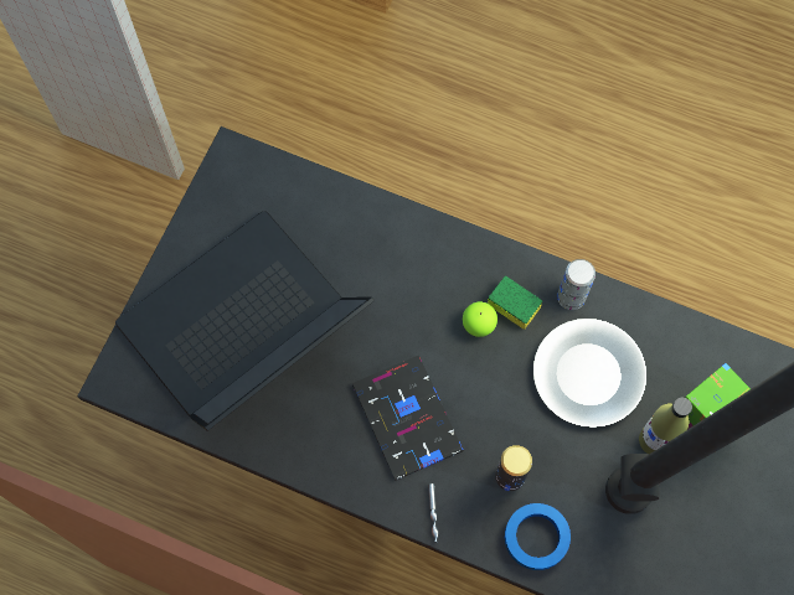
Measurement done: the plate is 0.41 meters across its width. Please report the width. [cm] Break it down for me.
Actual size: about 41.0 cm, as given
Answer: 41.0 cm
